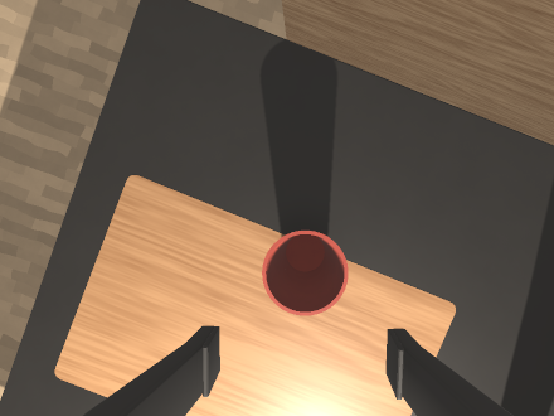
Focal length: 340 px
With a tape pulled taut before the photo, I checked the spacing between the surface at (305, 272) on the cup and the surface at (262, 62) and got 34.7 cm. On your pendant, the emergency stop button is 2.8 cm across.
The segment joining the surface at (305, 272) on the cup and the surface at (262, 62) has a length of 34.7 cm.
